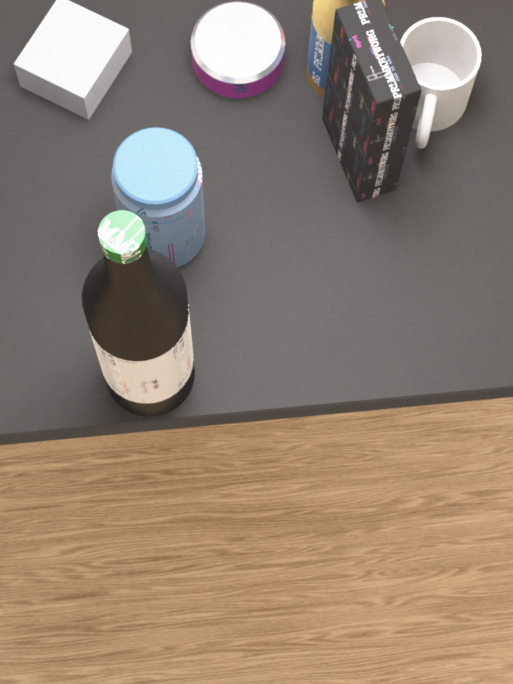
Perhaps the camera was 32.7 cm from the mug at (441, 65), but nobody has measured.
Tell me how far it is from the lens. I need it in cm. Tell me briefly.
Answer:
Approximately 125 cm.
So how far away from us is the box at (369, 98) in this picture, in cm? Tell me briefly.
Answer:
Looks like 105.2 cm.
